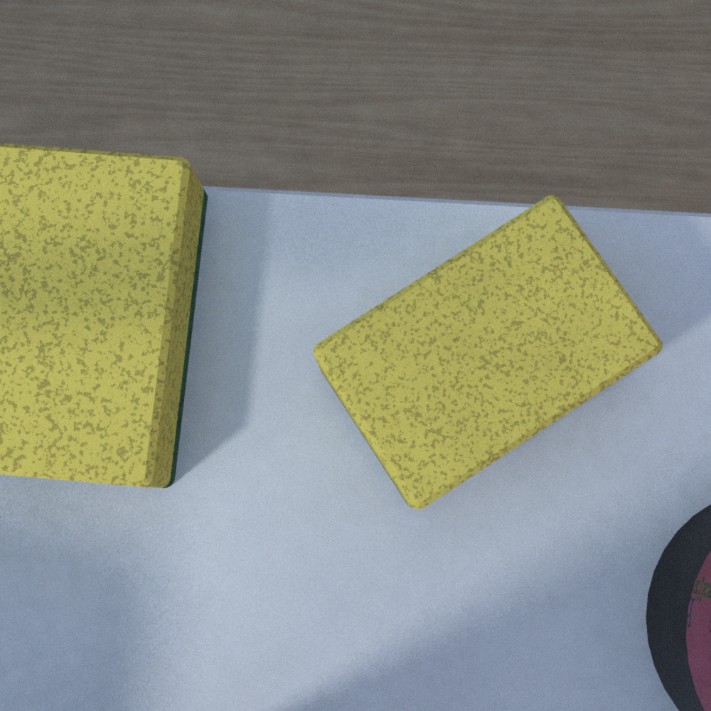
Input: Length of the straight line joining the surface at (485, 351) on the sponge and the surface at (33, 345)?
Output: Roughly 13.9 centimetres.
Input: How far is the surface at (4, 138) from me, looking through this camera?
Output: 103.7 centimetres or so.
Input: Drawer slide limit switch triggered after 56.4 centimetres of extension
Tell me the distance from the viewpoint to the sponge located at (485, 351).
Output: About 28 centimetres from the camera.
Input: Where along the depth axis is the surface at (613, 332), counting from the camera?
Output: Somewhere near 28 centimetres.
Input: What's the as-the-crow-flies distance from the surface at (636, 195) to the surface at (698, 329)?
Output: Around 73.8 centimetres, point to point.
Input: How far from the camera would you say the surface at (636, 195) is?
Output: 101 centimetres.
